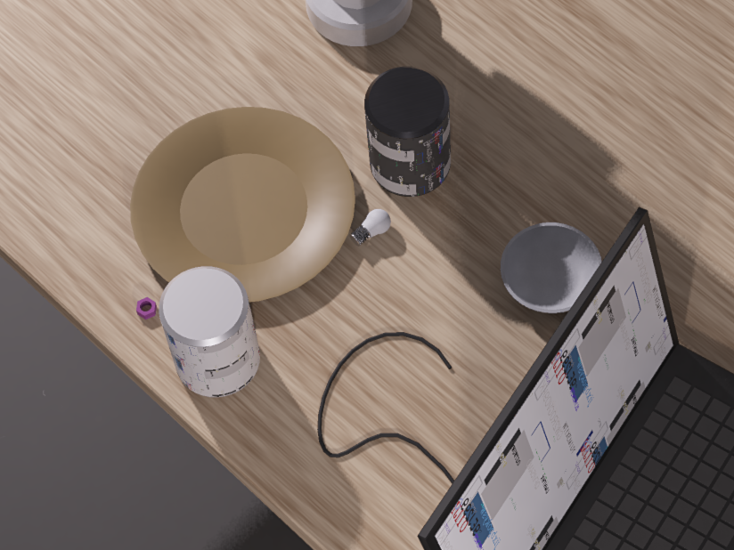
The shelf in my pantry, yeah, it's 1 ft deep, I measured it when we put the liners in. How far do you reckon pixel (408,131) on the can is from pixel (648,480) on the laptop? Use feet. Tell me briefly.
1.2 ft or so.
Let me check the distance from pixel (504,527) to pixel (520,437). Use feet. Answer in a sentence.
I get 0.3 ft.
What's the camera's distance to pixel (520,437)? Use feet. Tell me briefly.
Around 5.1 ft.
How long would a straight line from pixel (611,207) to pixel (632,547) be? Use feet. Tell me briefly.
roughly 1.1 ft
